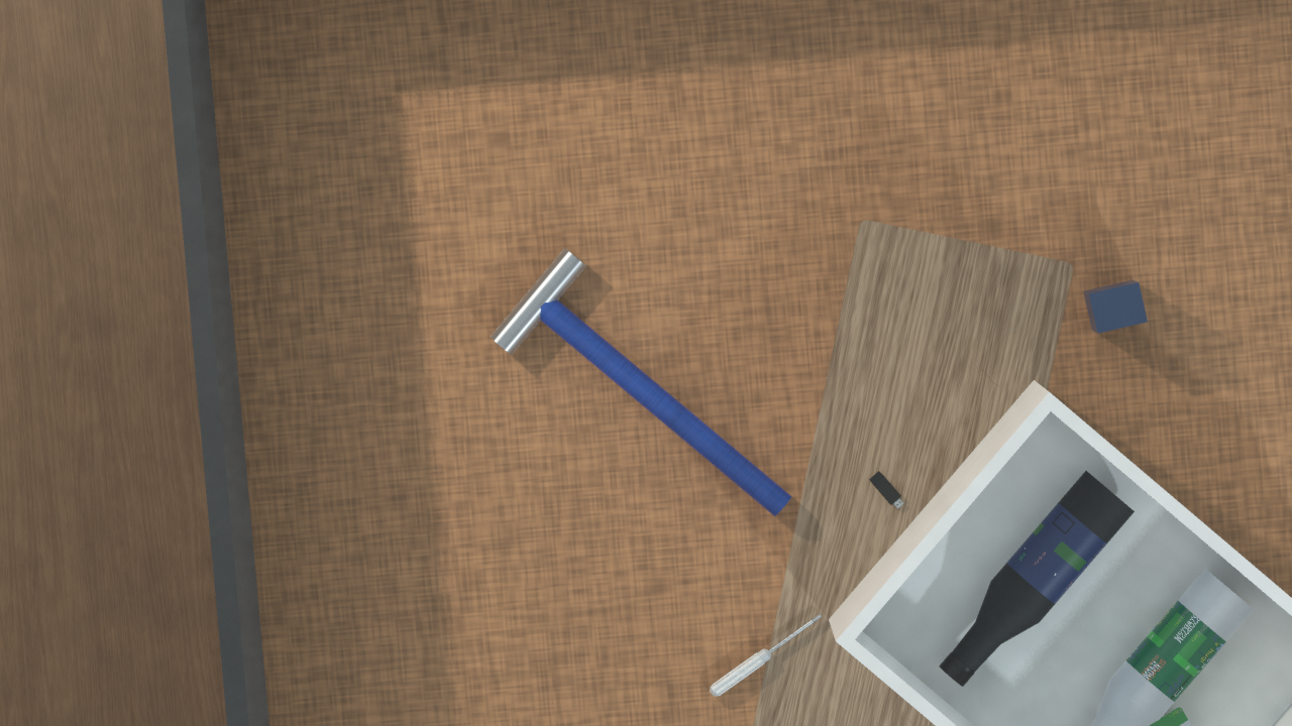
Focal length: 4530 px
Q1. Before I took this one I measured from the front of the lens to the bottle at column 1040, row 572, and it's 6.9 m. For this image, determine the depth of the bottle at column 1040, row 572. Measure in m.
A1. 6.9

